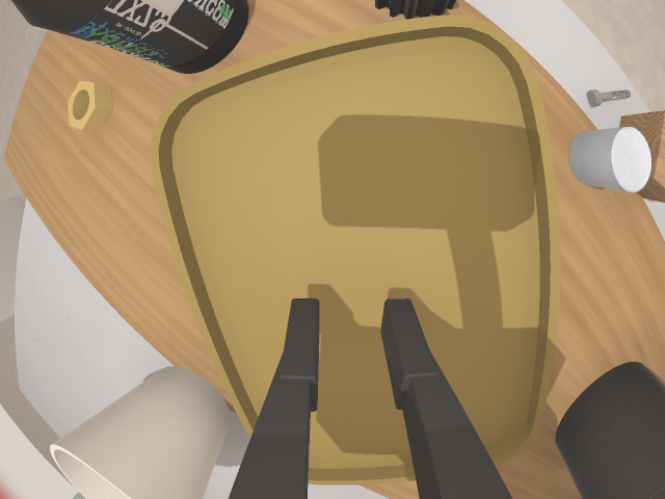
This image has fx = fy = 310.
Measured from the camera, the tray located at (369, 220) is 12.2 centimeters away.
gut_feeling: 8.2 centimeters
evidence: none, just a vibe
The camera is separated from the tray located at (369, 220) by 12.2 centimeters.
